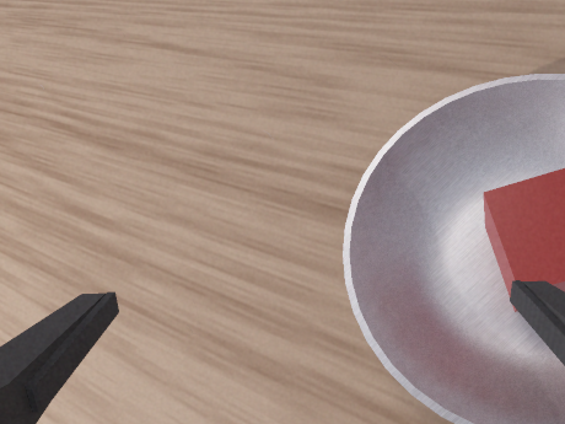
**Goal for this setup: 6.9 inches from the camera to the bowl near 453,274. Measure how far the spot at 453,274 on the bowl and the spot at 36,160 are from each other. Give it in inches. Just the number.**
12.5

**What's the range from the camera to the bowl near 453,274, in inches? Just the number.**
7.7

